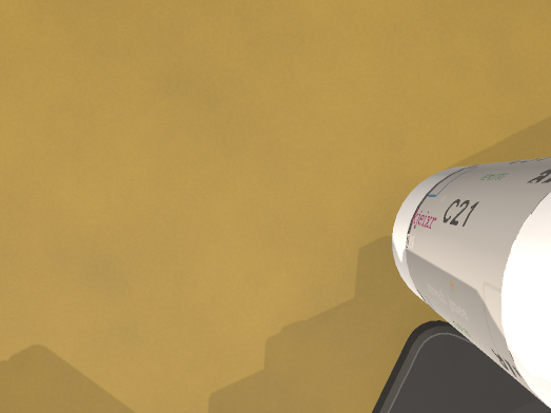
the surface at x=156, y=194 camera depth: 5 inches.
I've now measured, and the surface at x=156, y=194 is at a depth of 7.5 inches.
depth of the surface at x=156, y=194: 7.5 inches.
